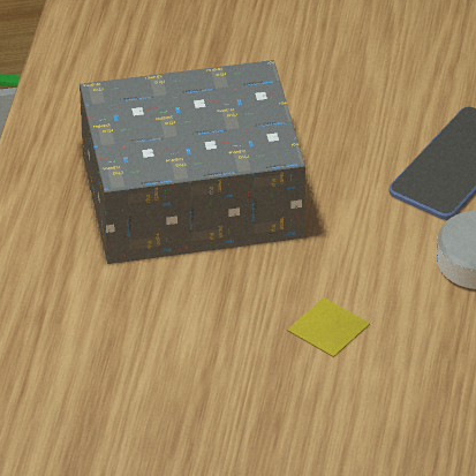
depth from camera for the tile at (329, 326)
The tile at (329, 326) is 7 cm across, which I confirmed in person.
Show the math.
Real size = 7.0 cm (your figure)
Edges: (304, 313), (352, 340)
Apparent size = sqrt((352 - 304)^2 + (340 - 313)^2) = 55 px
Focal length: about 3500 px
Distance = focal length * real size / apparent size = 3500 * 7.0 / 55 = 445.5 cm
